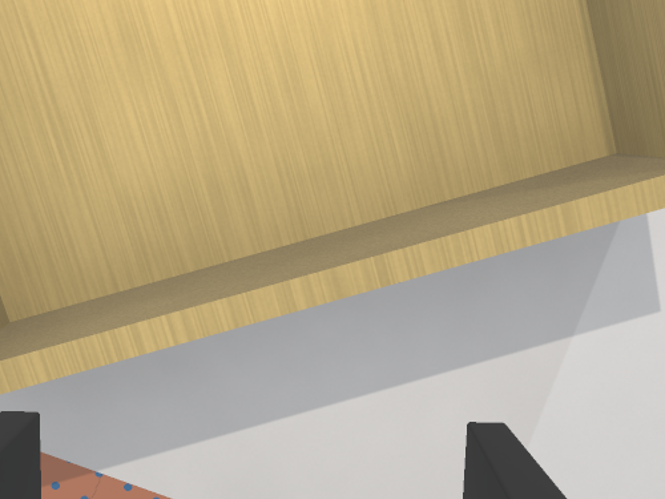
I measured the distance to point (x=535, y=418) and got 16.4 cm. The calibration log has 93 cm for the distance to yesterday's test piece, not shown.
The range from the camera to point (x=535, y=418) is 16.4 cm.
